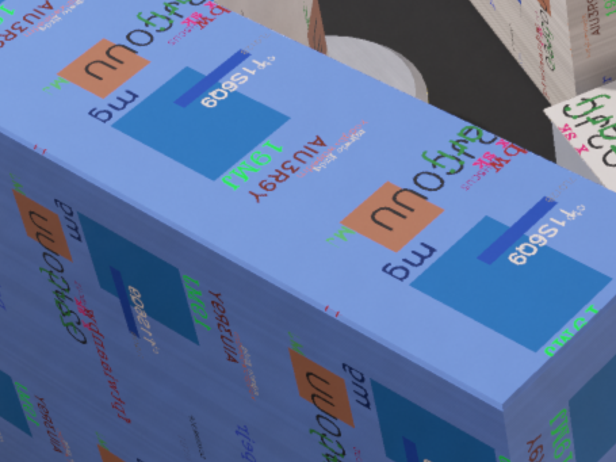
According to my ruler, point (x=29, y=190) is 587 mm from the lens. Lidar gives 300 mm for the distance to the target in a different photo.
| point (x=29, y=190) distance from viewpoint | 587 mm. |
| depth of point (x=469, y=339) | 502 mm. |
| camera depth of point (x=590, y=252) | 514 mm. |
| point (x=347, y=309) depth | 514 mm. |
